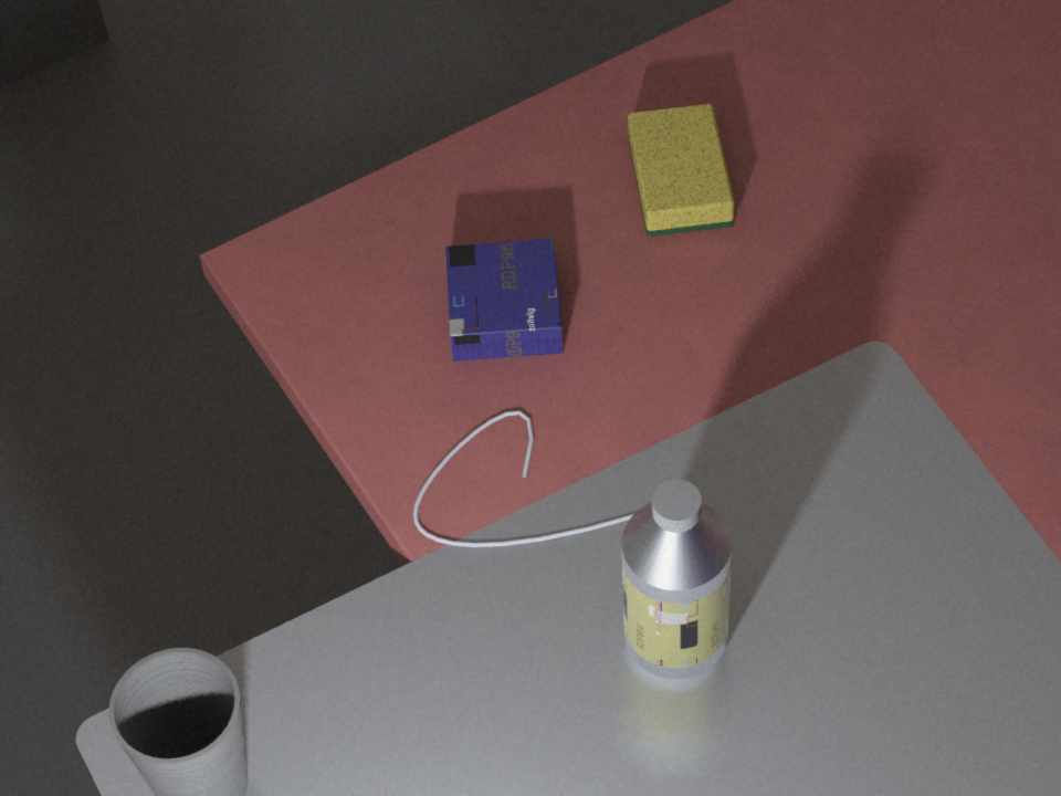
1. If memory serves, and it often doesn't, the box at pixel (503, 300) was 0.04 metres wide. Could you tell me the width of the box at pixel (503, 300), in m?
approximately 0.08 metres
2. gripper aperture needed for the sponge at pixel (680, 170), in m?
approximately 0.07 metres
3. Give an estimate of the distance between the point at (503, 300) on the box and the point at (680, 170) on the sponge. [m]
approximately 0.18 metres
